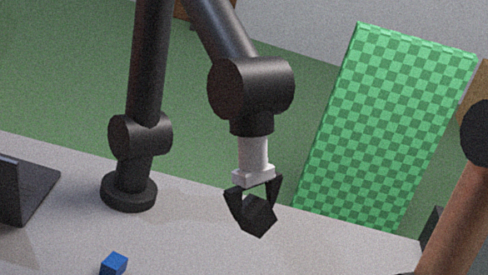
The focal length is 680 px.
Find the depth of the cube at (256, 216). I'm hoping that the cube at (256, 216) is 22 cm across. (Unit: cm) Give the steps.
Actual size ~ 6.0 cm
Endpoints: (242, 209), (273, 224)
Size in the image = sqrt((273 - 242)**2 + (224 - 209)**2) = 34 px
Depth = focal length * actual size / size in the image = 680 * 6.0 / 34 = 120.0 cm
